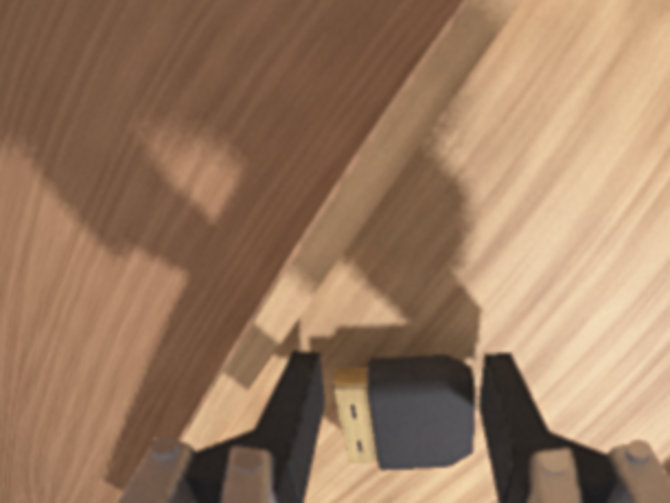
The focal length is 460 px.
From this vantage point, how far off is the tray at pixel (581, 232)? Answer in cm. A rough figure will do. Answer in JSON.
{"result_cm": 9}
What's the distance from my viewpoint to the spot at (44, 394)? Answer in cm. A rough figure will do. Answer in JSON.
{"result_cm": 15}
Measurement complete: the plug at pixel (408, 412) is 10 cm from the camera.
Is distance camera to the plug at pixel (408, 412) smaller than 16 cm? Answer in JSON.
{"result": true}
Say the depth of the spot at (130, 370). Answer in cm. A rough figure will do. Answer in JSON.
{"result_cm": 13}
